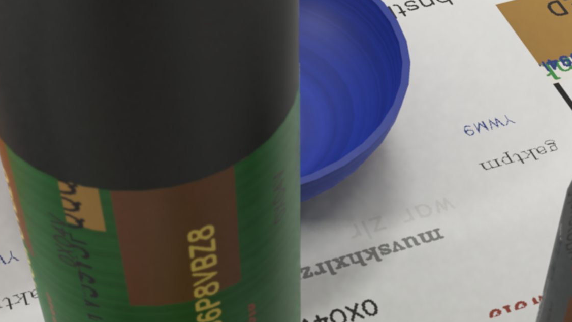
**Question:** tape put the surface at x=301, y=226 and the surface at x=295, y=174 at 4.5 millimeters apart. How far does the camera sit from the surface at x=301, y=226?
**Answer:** 463 millimeters

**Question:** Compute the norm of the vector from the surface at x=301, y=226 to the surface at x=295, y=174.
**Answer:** It looks closer to 149 millimeters, so I'd double-check that 4.5 millimeters.

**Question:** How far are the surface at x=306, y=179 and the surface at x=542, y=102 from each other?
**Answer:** 130 millimeters

